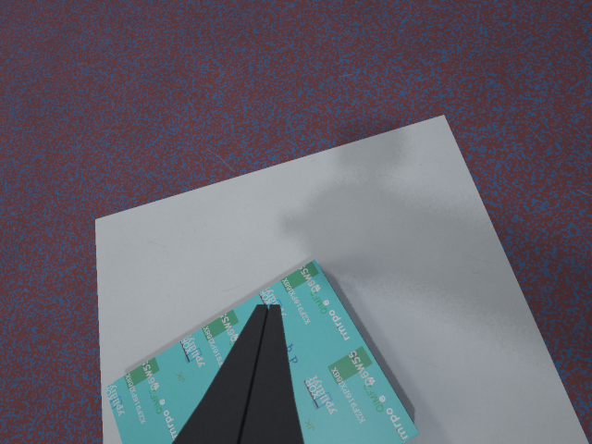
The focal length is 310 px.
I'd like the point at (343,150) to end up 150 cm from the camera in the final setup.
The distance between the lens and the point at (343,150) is 26 cm.
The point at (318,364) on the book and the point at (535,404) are 14 cm apart.
